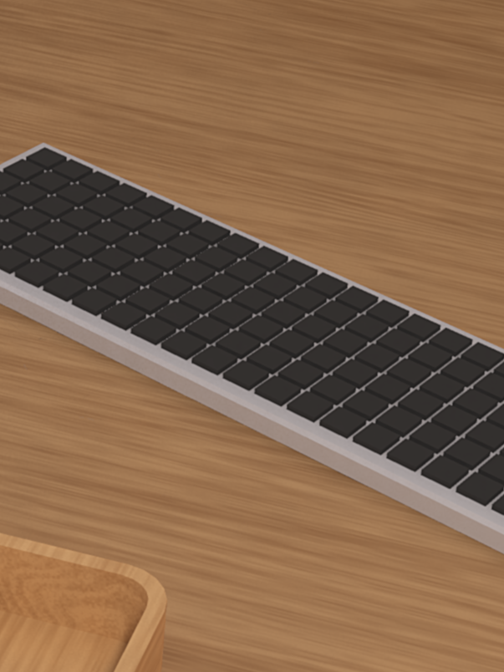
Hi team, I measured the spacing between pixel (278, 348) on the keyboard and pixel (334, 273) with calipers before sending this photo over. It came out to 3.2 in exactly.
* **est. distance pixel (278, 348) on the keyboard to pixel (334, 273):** 3.2 in
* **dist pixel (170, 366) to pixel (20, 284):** 3.9 in
